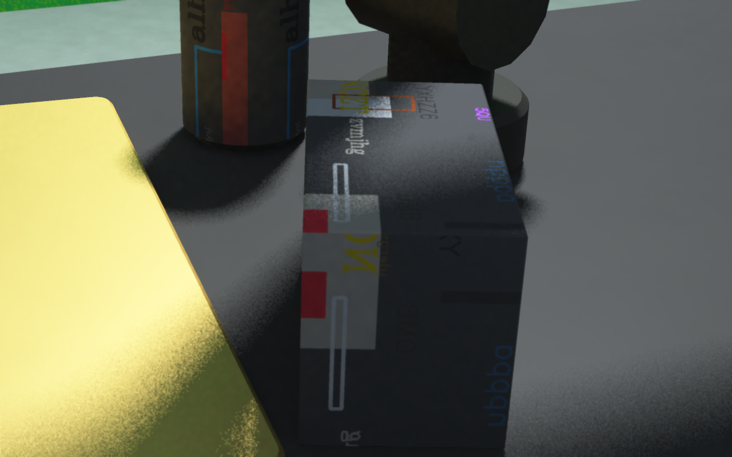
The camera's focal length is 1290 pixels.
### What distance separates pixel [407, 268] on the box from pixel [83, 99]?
They're about 12.6 inches apart.

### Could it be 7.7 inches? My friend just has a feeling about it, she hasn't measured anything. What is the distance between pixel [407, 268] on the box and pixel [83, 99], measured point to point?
Looks like 12.6 inches.

